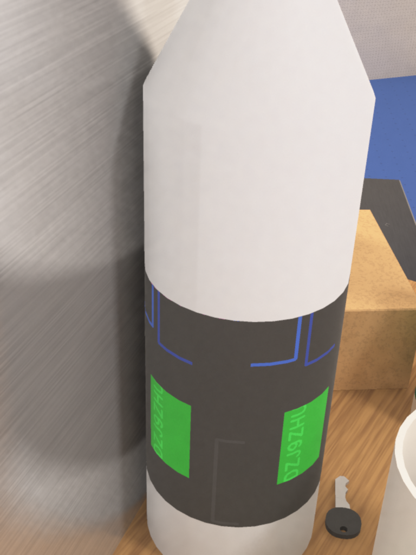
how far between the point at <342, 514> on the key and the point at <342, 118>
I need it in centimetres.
about 24 cm

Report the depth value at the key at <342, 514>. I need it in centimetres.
about 44 cm

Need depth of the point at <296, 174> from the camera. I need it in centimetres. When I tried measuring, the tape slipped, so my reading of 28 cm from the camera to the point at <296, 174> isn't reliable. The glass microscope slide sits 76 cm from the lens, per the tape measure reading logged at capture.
about 29 cm

